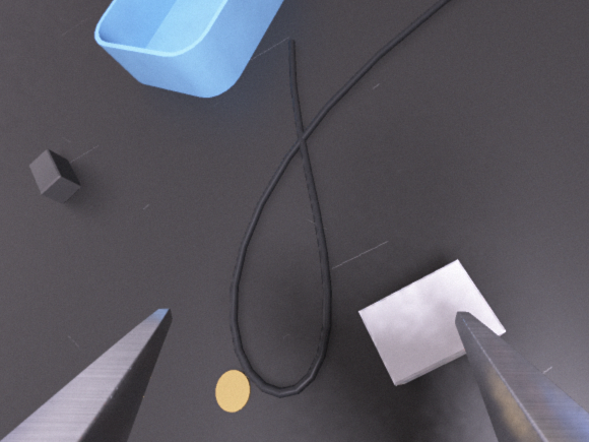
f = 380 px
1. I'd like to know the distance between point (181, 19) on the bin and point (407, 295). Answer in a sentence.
The 3D distance between point (181, 19) on the bin and point (407, 295) comes to 388 mm.
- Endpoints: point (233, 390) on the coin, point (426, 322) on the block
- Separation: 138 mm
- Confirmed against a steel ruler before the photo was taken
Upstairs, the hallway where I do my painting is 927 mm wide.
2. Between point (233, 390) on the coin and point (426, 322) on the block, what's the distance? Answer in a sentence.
Point (233, 390) on the coin and point (426, 322) on the block are 138 mm apart.
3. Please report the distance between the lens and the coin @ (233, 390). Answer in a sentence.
The coin @ (233, 390) sits 252 mm from the camera.
